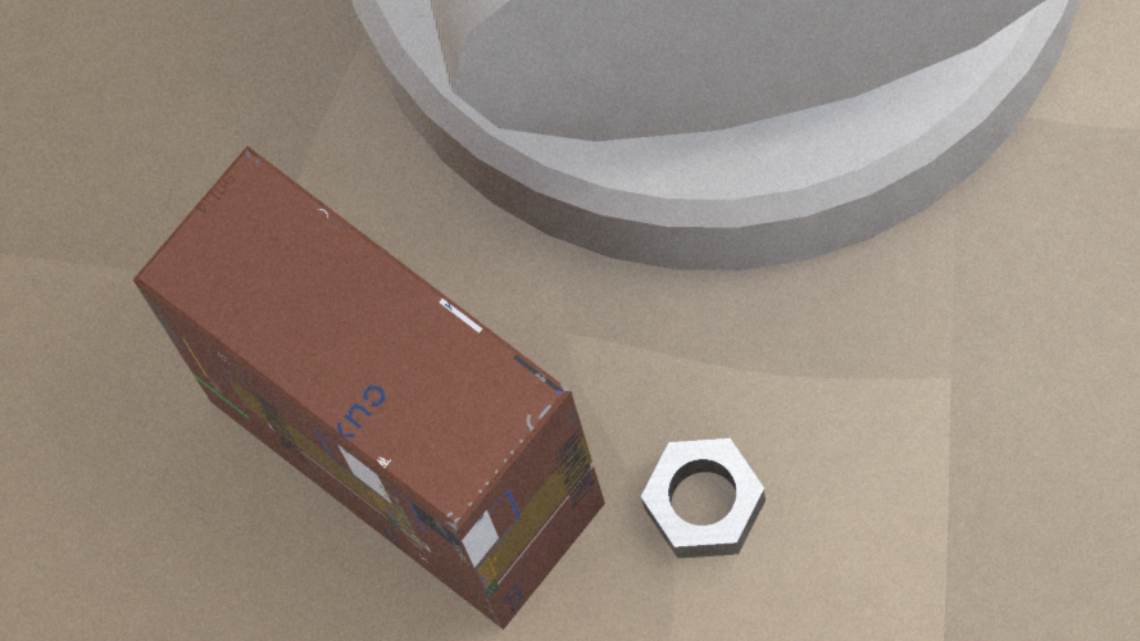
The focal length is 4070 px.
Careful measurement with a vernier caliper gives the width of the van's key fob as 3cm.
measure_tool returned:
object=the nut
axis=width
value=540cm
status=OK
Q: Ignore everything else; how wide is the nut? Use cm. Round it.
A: I think there's been a mix-up: it looks like 2cm, not 540cm.
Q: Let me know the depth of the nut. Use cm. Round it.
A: 74cm
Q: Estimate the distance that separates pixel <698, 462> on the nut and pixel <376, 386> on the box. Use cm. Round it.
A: 9cm
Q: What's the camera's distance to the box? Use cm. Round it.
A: 67cm
